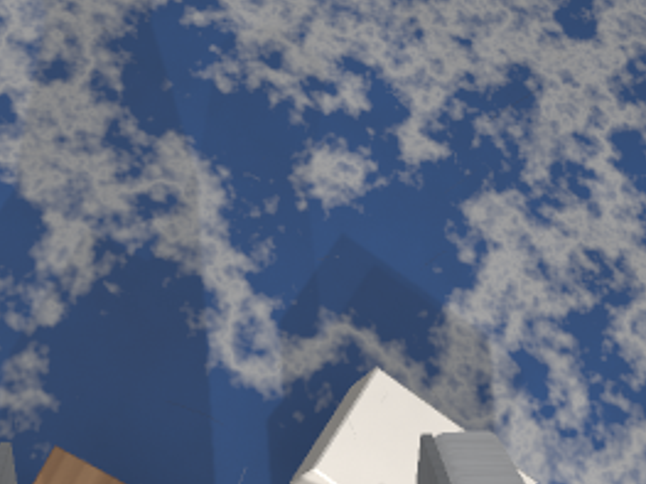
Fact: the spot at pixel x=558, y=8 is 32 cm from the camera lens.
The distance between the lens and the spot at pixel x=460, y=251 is 27 cm.
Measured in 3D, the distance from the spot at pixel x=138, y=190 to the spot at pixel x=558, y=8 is 16 cm.
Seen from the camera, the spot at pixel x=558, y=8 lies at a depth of 32 cm.
